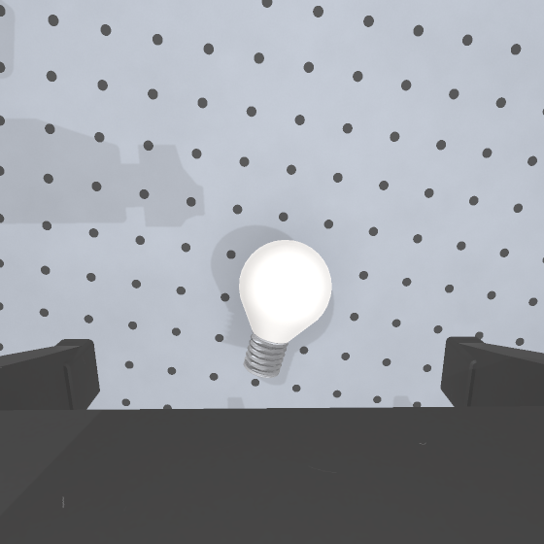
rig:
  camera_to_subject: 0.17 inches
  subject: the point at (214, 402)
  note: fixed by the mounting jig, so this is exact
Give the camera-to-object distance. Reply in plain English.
It looks closer to 12.2 inches, so I'd double-check that 0.17 inches.
